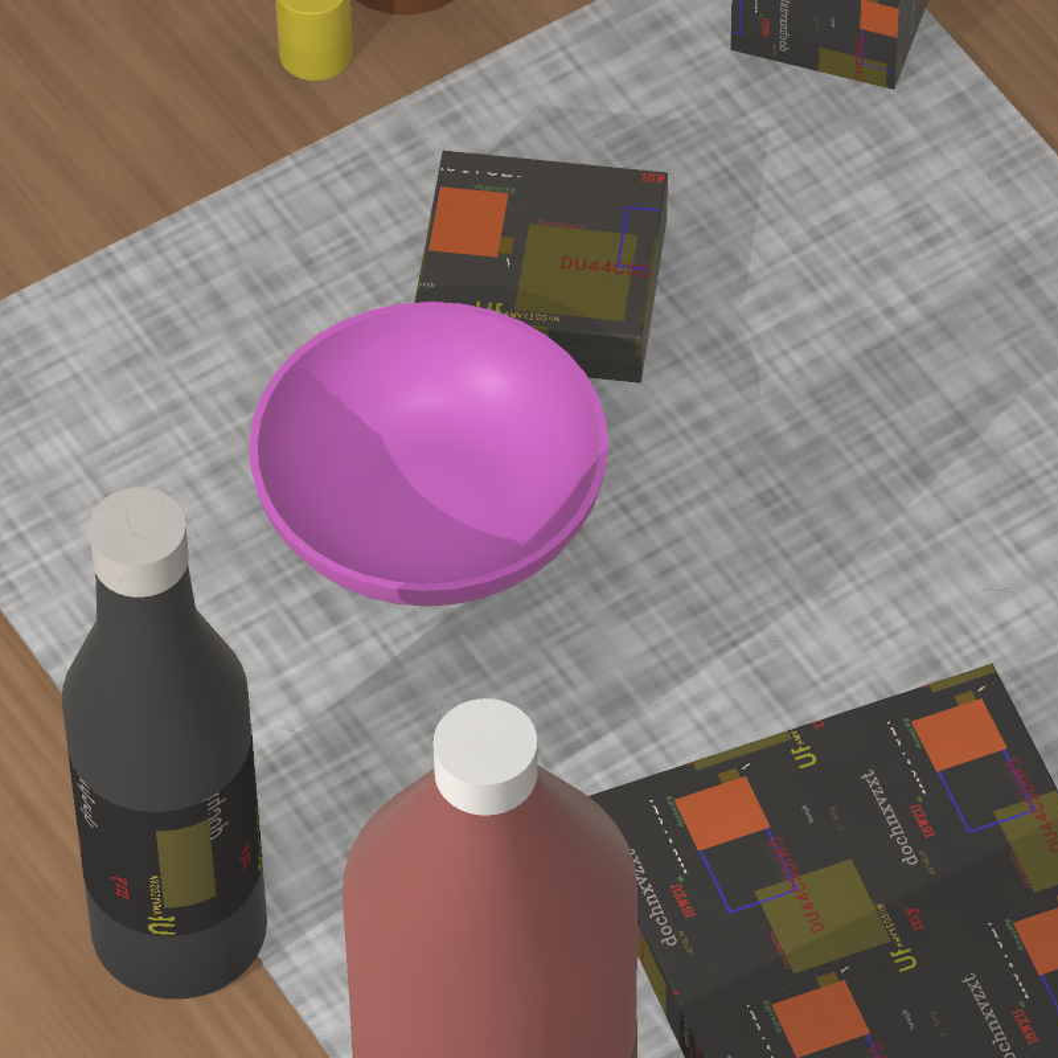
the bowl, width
Looks like 0.13 metres.
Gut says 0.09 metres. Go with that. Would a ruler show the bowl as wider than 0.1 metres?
yes
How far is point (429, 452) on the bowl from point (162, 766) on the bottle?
Close to 0.27 metres.
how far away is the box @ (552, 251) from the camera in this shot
Maybe 2.33 metres.
